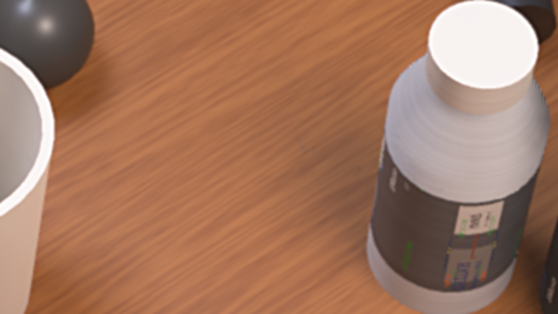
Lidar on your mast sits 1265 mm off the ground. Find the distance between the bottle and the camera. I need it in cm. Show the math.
Real size ~ 4.6 cm
Edge pixels: (384, 140), (537, 176)
Size in pixels = sqrt((537 - 384)**2 + (176 - 140)**2) = 157 px
Focal length ~ 2320 px
Distance from the camera = focal length * real size / size in pixels = 2320 * 4.6 / 157 = 68.0 cm
